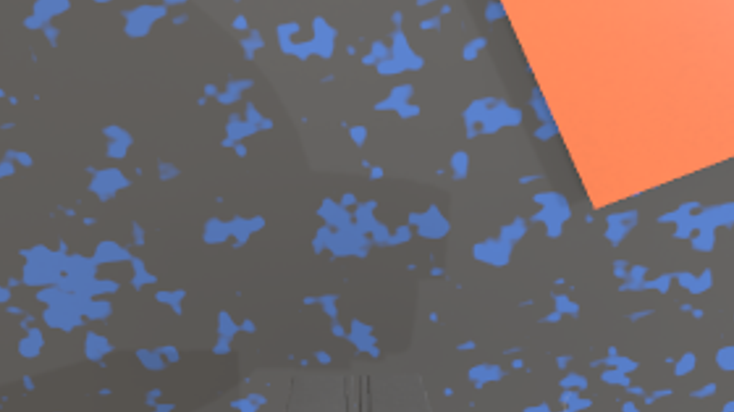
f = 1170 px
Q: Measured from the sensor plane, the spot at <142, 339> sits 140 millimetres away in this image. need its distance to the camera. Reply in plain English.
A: It's 140 millimetres away.
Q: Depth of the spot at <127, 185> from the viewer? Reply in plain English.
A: Depth: 128 millimetres.
